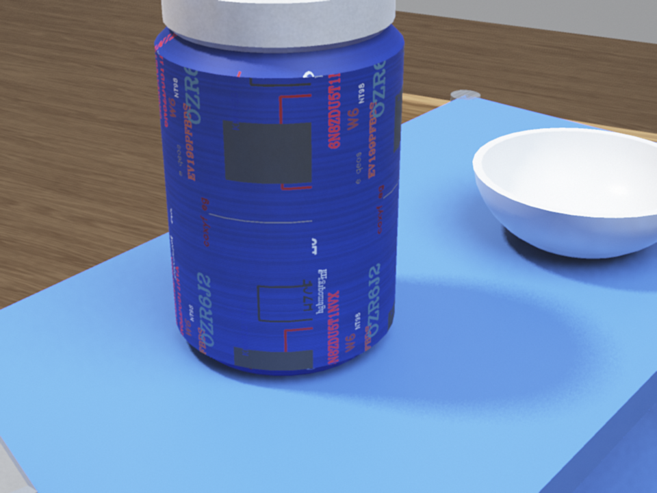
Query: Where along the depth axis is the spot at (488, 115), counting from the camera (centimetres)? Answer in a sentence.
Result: Measured from the camera, the spot at (488, 115) is 50.2 cm away.
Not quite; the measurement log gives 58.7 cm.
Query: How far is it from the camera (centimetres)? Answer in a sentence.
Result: Relative to the camera, the spot at (488, 115) sits at a depth of 58.7 cm.
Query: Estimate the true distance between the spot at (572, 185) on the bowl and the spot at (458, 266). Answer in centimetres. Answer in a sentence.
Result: The distance from the spot at (572, 185) on the bowl to the spot at (458, 266) is 8.5 cm.
